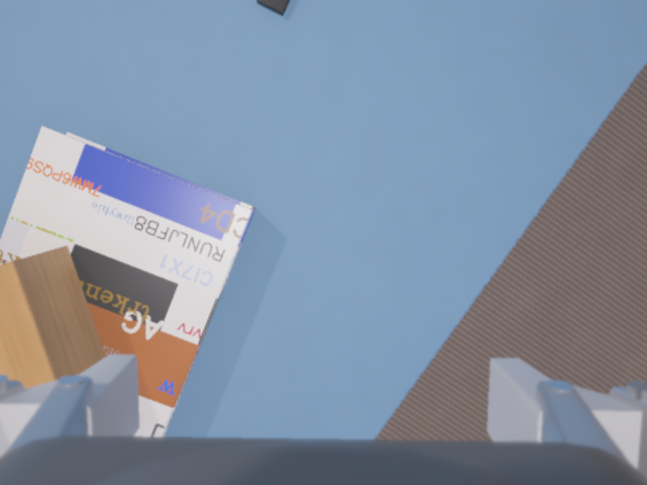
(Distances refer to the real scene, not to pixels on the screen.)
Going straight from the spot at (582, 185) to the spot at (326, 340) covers 81.3 cm.
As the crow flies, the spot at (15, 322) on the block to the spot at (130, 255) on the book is 7 cm.
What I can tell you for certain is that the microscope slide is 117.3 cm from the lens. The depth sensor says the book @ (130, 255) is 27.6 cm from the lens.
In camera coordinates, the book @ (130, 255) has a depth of 27.6 cm.
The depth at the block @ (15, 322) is 21.9 cm.
